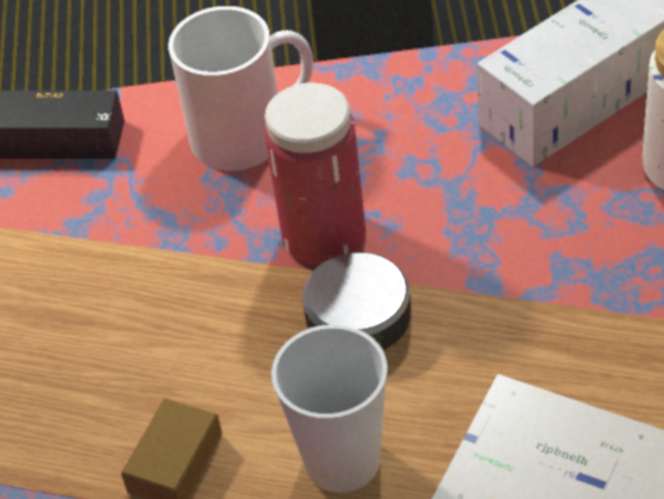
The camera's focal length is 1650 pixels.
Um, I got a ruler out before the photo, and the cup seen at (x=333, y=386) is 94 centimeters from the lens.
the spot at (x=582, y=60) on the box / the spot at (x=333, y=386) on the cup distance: 29 centimeters
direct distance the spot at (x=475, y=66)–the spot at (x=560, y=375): 27 centimeters
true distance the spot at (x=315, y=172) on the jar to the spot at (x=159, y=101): 22 centimeters
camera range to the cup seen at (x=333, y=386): 94 centimeters
